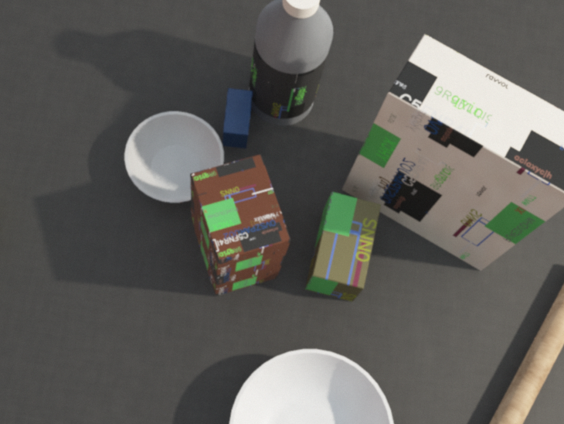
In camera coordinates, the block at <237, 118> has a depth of 0.749 metres.
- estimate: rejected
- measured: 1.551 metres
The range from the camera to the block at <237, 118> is 1.551 metres.
